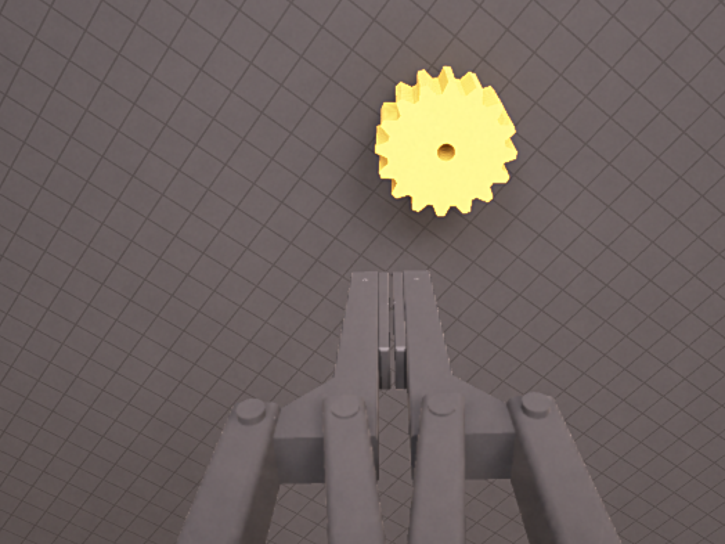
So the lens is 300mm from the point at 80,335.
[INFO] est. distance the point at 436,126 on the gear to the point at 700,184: 114mm.
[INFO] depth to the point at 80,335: 300mm.
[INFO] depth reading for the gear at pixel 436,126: 221mm.
